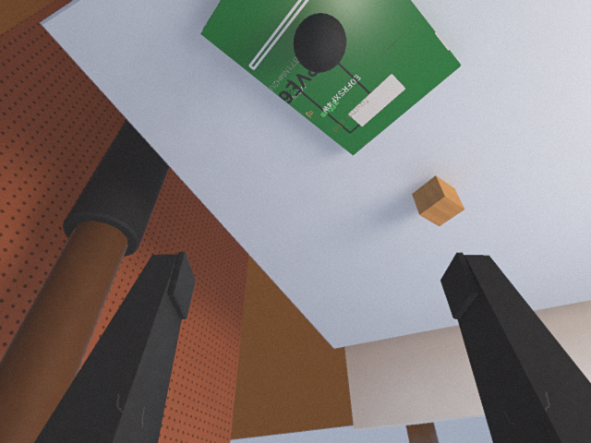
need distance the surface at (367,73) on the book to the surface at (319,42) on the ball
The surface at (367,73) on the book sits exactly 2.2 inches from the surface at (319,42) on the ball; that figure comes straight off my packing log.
It comes to 2.2 inches.
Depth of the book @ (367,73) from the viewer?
It's 9.2 inches away.
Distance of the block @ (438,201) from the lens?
The camera is 11.7 inches from the block @ (438,201).
